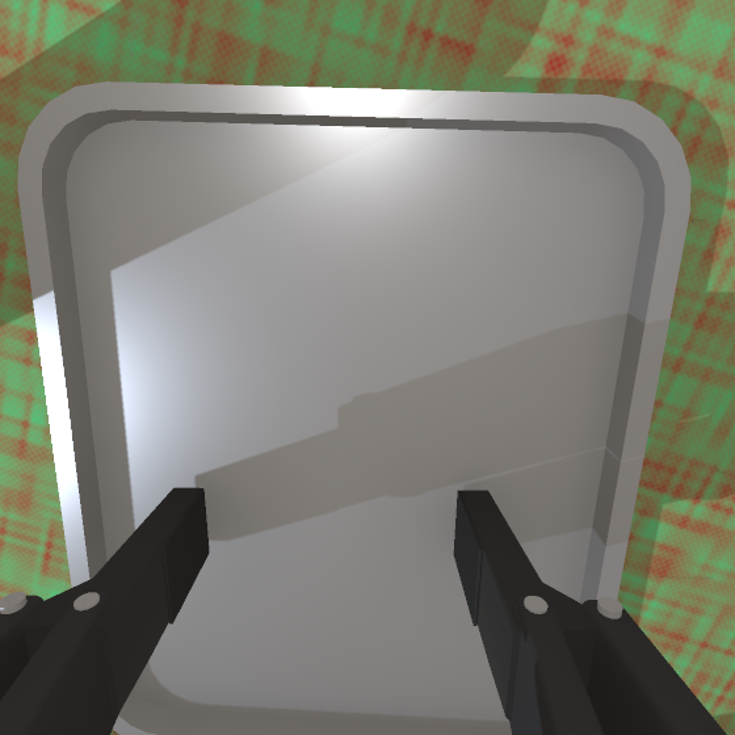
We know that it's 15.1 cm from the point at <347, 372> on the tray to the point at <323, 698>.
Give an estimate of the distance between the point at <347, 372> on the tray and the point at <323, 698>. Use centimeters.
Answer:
15.1 cm
